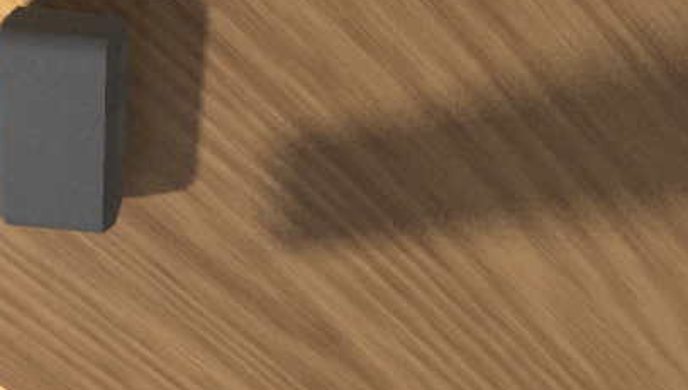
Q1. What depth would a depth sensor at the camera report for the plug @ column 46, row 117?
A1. It's roughly 18.7 centimeters from the lens.

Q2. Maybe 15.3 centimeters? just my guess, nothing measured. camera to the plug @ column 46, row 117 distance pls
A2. I'd estimate 18.7 centimeters.

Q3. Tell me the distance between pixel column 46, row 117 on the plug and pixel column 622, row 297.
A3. Roughly 13 centimeters.

